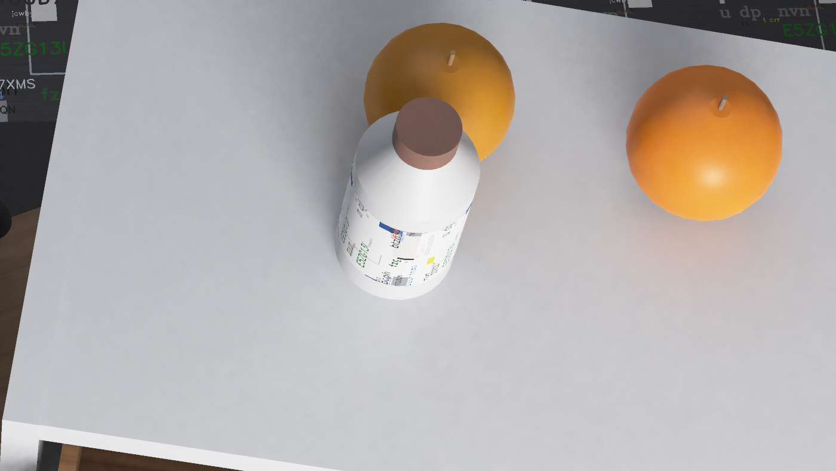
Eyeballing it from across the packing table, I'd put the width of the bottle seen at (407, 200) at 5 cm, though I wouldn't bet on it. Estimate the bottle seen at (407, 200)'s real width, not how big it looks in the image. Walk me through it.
Depth ≈ 141.1 cm
Opposite edges: (349, 179), (467, 216)
Apparent size = √((467 - 349)² + (216 - 179)²) = 124 px
Focal length ≈ 3100 px
Actual size = depth · apparent size / focal length = 141.1 · 124 / 3100 = 5.6 cm
